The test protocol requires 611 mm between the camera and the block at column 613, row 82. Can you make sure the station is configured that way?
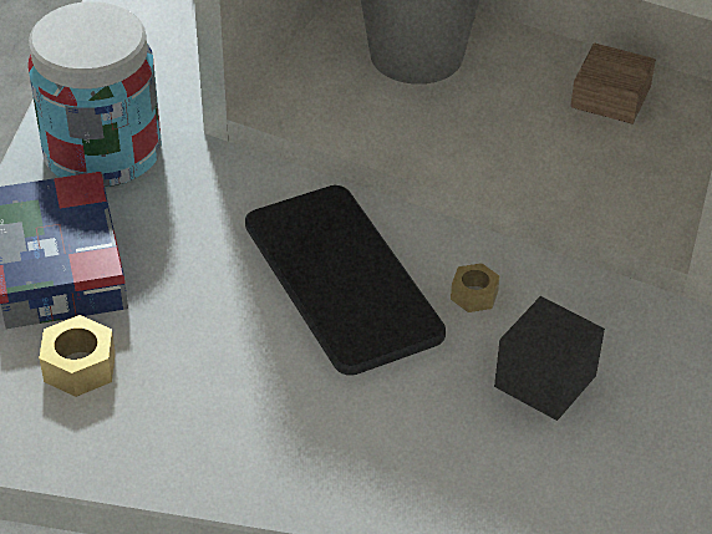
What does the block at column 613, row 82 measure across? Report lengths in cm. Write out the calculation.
Depth ≈ 106.3 cm
Edge pixels: (578, 73), (648, 92)
Apparent size = √((648 − 578)² + (92 − 73)²) = 73 px
Focal length ≈ 1670 px
Physical size = depth × apparent size ÷ focal length = 106.3 × 73 ÷ 1670 = 4.6 cm
